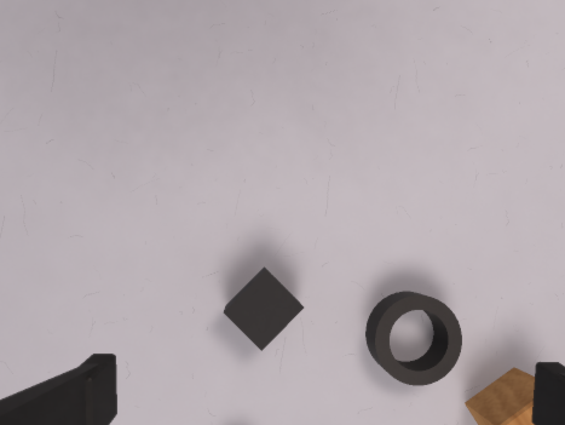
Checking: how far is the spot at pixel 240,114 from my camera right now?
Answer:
about 25.3 cm
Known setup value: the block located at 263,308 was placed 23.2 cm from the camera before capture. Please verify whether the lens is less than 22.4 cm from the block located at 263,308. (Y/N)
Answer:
N
